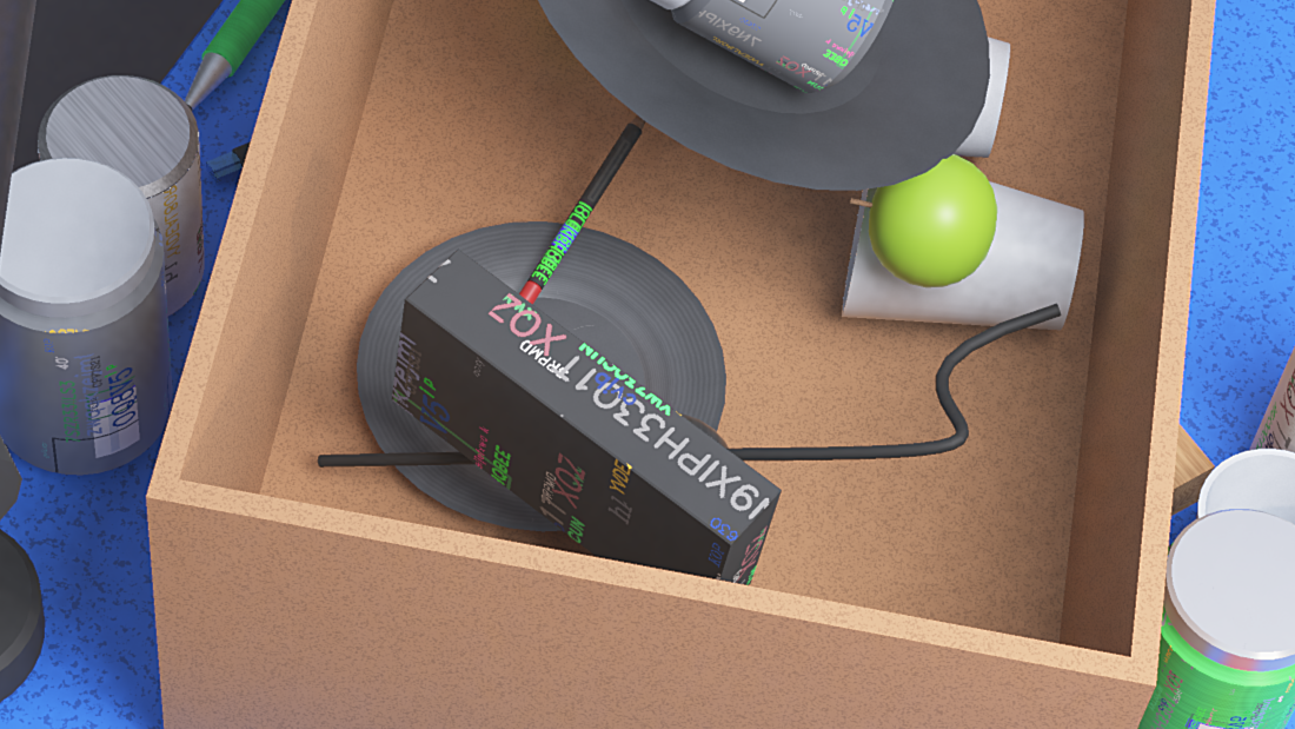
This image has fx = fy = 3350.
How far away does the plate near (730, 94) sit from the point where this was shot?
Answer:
153 cm
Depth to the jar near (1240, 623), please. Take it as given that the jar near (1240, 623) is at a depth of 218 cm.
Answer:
218 cm
